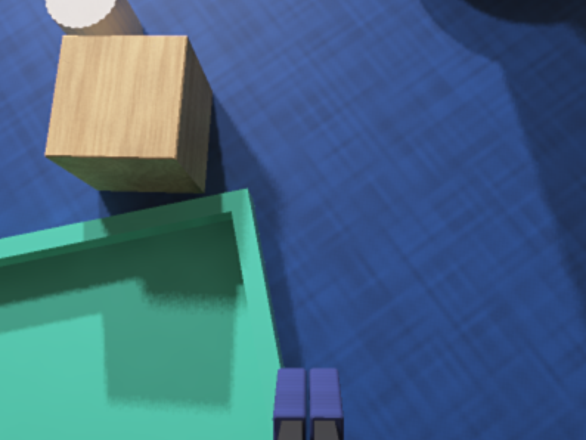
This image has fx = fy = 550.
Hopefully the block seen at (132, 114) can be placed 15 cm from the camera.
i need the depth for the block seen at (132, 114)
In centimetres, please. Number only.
17.8

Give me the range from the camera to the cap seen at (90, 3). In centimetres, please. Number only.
20.2

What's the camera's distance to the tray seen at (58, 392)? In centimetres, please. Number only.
20.1

